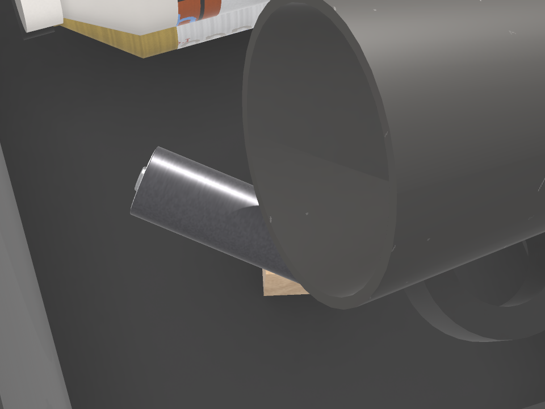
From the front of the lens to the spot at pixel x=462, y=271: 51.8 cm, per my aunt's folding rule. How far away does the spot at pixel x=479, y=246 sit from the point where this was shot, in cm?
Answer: 30.7 cm.
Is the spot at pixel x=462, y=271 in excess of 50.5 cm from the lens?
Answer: Yep.
